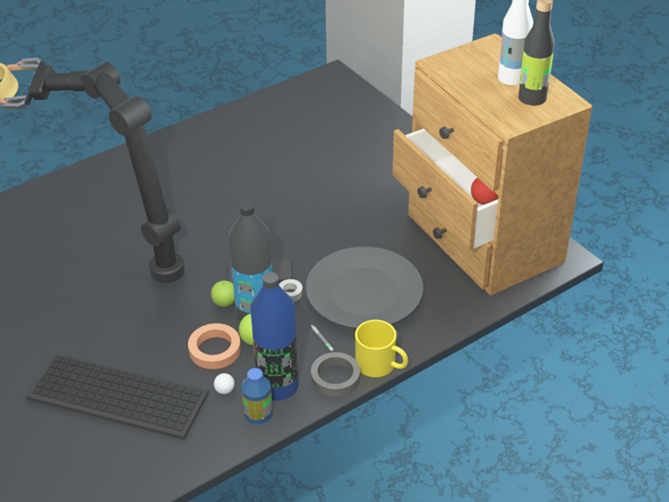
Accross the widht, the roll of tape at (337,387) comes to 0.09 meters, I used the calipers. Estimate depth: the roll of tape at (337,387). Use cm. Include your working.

Physical span: about 9.0 cm (as stated)
Opposite edges: (311, 374), (359, 374)
Apparent span = 359 - 311 = 48 px
Focal length: about 1120 px
Distance from the camera = focal length * physical span / apparent span = 1120 * 9.0 / 48 = 210.0 cm
